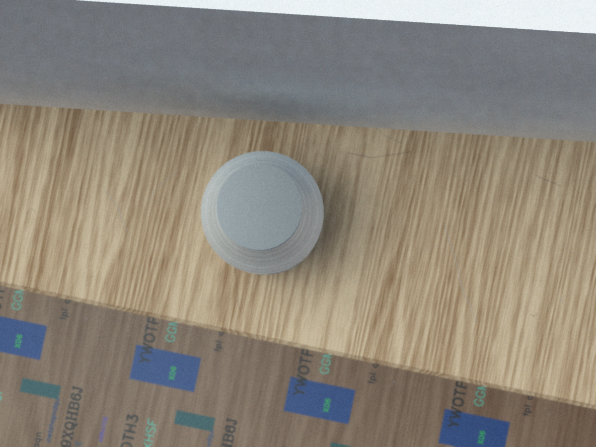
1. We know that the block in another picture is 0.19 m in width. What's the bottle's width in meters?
0.046 m
